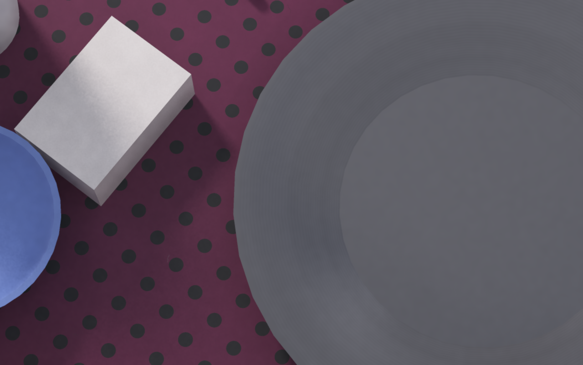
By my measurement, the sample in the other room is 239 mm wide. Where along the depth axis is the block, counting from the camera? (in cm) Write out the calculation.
True size: about 7.1 cm
Endpoints: (54, 170), (156, 49)
Size in pixels = sqrt((156 - 54)^2 + (170 - 49)^2) = 158 px
Focal length: about 1670 px
Distance = focal length * true size / size in pixels = 1670 * 7.1 / 158 = 75.0 cm
